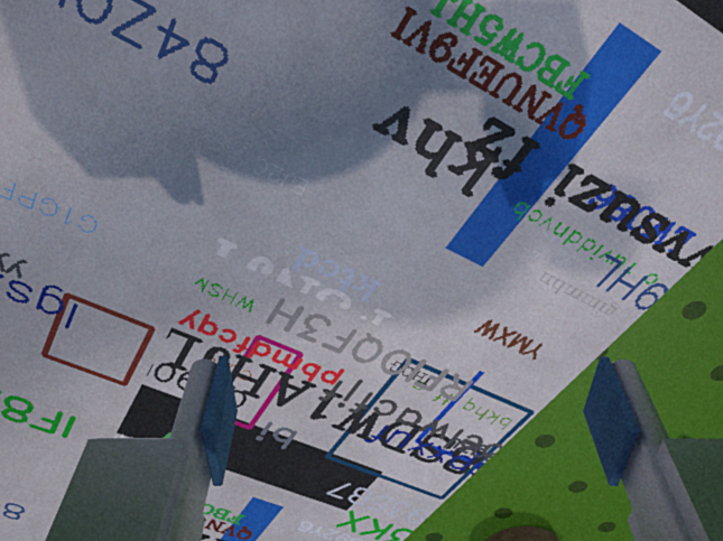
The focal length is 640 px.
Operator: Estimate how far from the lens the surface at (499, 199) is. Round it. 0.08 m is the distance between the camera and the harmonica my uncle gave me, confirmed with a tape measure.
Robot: Approx. 0.16 m
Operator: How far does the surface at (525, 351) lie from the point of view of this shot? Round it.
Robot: Approx. 0.19 m
